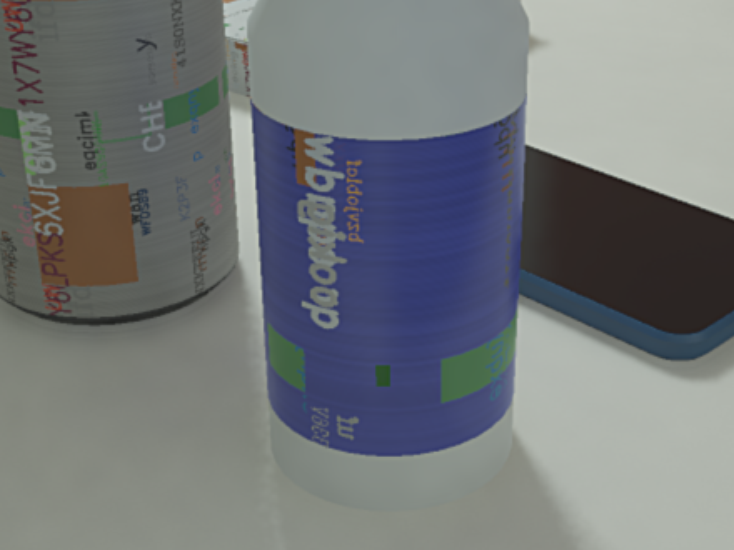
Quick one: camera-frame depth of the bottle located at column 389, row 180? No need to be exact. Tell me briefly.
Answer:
Approximately 25 cm.
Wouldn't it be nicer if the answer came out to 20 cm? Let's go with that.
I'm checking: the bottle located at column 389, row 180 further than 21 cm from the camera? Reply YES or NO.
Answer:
YES
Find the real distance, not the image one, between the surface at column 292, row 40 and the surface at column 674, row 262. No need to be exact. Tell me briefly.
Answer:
Around 17 cm, point to point.
